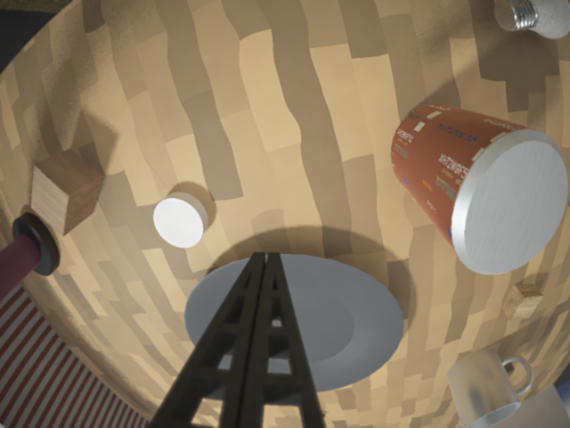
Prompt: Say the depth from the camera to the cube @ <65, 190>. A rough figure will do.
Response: Looks like 7in.

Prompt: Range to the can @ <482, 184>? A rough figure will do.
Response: The can @ <482, 184> sits about 3in away.

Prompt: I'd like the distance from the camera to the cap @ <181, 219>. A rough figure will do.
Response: That's 9in.

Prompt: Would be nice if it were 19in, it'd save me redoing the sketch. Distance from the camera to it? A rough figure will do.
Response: I'd say 9in.

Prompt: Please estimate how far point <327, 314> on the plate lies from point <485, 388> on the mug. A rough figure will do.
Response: I get 10in.

